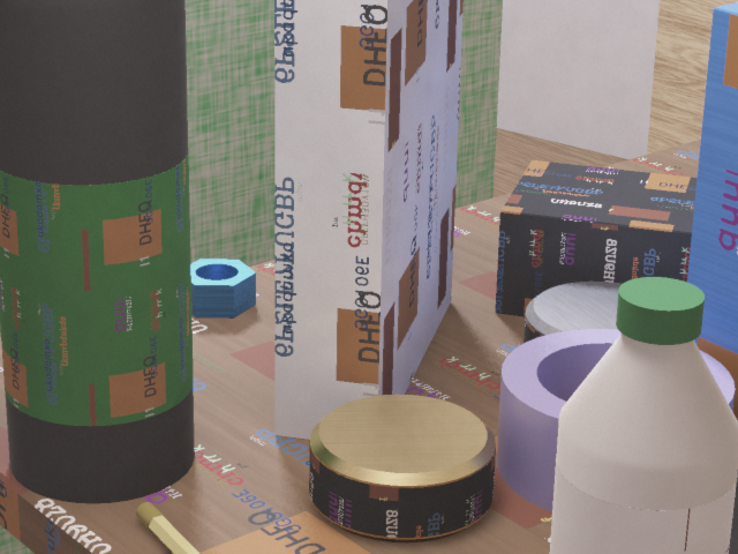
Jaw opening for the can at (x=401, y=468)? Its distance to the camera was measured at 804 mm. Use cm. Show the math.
Depth = 80.4 cm (as stated)
Opposite edges: (309, 468), (494, 468)
Size in the image = 494 − 309 = 185 px
Focal length ≈ 1790 px
Real size = depth × size in the image ÷ focal length = 80.4 × 185 ÷ 1790 = 8.3 cm
